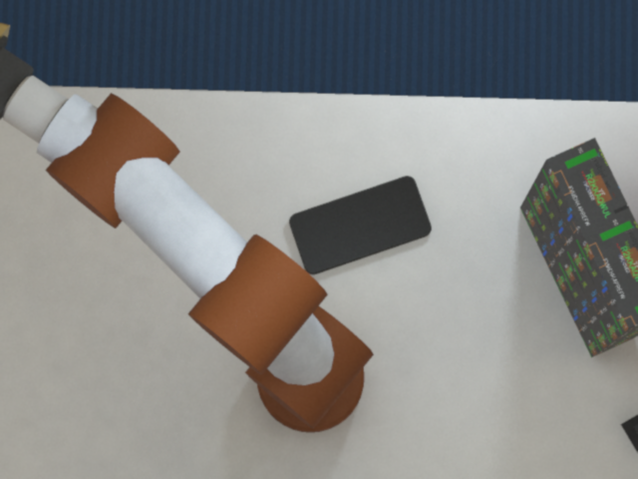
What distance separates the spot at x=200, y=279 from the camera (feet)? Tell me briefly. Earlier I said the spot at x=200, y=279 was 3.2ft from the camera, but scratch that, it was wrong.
Maybe 6.7ft.
